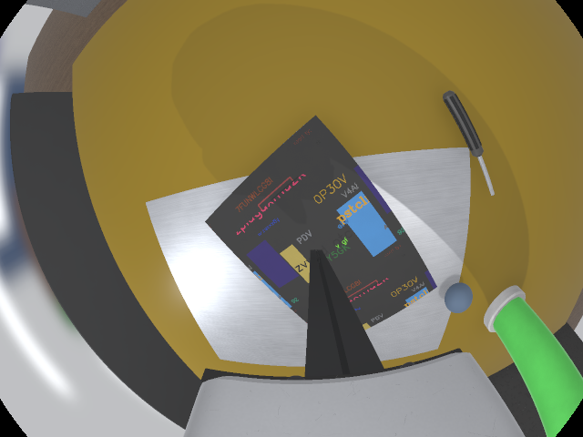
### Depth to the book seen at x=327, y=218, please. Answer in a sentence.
The range from the camera to the book seen at x=327, y=218 is 20.3 cm.

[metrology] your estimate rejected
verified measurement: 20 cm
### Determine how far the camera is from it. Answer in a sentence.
Seen from the camera, the book seen at x=327, y=218 lies at a depth of 20 cm.

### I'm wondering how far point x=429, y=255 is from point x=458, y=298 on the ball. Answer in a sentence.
A string stretched from point x=458, y=298 on the ball to point x=429, y=255 would measure 6.8 cm.

